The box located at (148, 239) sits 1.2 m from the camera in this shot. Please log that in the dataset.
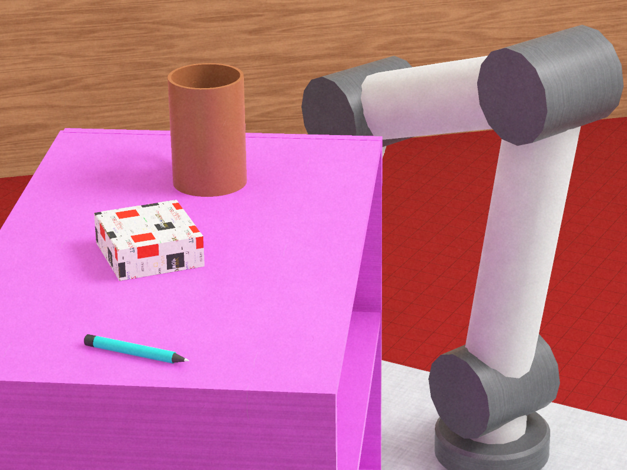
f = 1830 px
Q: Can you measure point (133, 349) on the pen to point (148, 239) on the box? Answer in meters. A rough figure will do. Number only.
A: 0.1
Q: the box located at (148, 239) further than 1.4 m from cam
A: nope
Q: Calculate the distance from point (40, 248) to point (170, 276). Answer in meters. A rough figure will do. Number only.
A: 0.1
